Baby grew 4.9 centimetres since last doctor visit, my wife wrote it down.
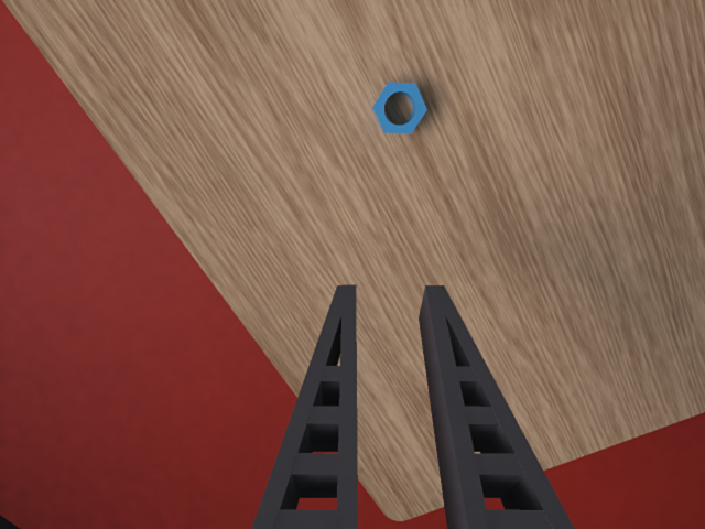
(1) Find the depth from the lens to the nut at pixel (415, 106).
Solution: The depth is 15.9 centimetres.
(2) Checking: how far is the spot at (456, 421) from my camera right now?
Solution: I'd say 7.5 centimetres.
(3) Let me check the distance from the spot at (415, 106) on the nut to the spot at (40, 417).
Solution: Looks like 27.7 centimetres.
